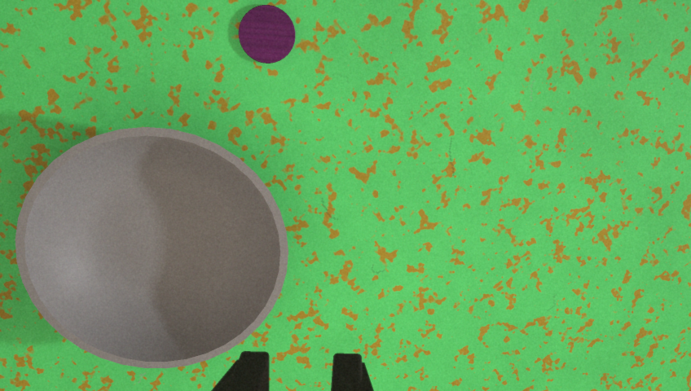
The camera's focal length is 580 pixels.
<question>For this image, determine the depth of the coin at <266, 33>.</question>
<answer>The camera sees the coin at <266, 33> at a depth of 0.213 m.</answer>
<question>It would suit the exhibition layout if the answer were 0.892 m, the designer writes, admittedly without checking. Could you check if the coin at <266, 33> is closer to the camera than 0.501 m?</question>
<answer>Yes.</answer>
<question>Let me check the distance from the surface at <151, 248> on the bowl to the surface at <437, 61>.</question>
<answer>The direct distance between the surface at <151, 248> on the bowl and the surface at <437, 61> works out to 0.135 m.</answer>
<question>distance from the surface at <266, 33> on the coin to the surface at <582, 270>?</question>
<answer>The surface at <266, 33> on the coin and the surface at <582, 270> are 0.176 m apart.</answer>
